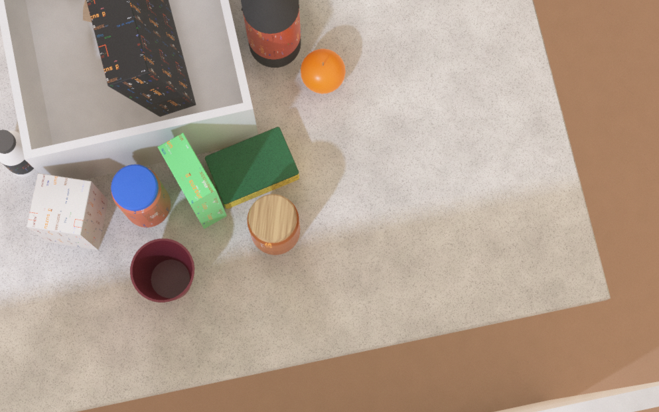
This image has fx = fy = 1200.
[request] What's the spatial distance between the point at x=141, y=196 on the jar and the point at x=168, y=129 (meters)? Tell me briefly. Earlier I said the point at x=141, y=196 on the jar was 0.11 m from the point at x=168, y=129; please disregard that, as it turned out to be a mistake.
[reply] ~0.1 m
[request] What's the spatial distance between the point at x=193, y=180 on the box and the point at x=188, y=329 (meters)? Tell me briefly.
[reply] My estimate is 0.25 m.
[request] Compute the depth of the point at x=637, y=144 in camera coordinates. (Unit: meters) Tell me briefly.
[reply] Depth: 2.43 m.
